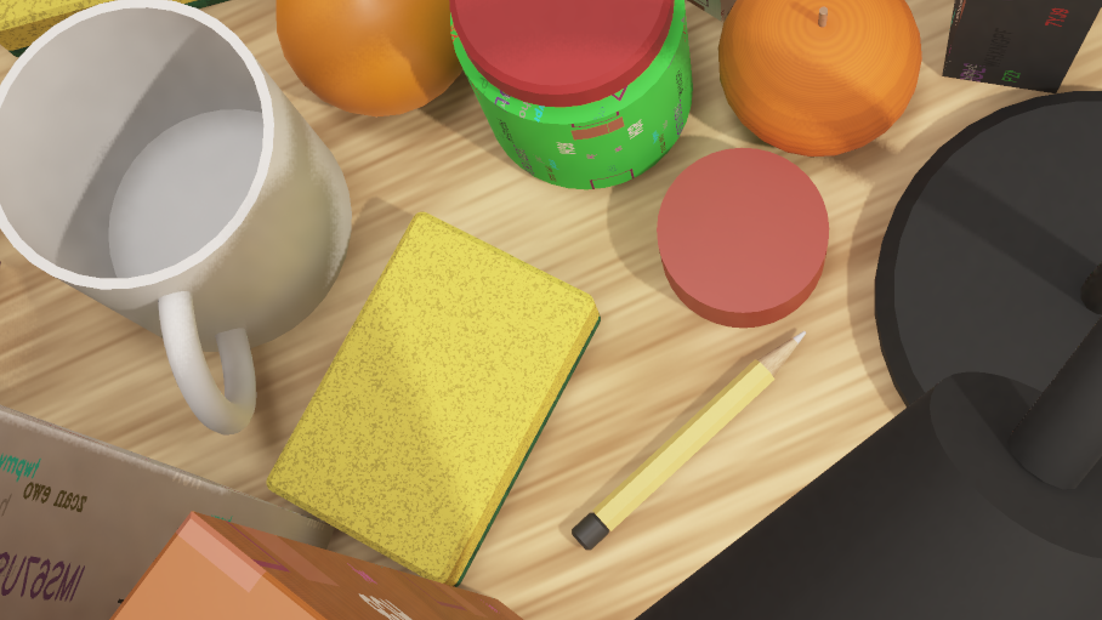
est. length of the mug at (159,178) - 126 millimeters
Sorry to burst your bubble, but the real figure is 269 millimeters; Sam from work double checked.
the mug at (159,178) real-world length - 269 millimeters
